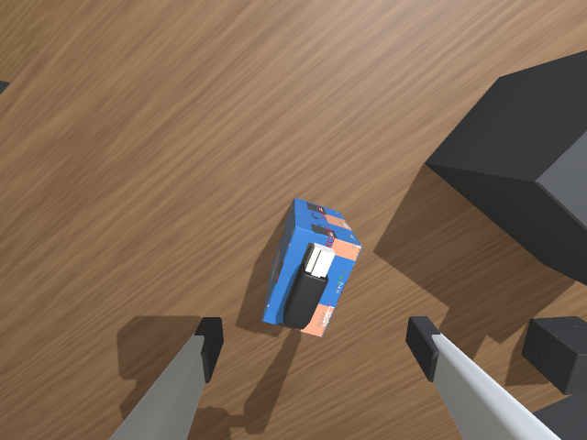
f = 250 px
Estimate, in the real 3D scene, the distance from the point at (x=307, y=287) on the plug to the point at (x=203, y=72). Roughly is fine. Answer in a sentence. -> Taking depth into account, the point at (x=307, y=287) on the plug and the point at (x=203, y=72) are 7 inches apart.
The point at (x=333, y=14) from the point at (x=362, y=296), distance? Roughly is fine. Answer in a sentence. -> The straight-line distance between the point at (x=333, y=14) and the point at (x=362, y=296) is 9 inches.
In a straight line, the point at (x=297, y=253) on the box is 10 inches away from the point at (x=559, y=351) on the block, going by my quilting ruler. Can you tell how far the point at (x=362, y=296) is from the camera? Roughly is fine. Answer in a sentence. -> In camera coordinates, the point at (x=362, y=296) has a depth of 9 inches.
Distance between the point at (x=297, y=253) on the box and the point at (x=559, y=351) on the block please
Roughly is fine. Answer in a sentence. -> Measured point to point, the point at (x=297, y=253) on the box and the point at (x=559, y=351) on the block are 10 inches apart.
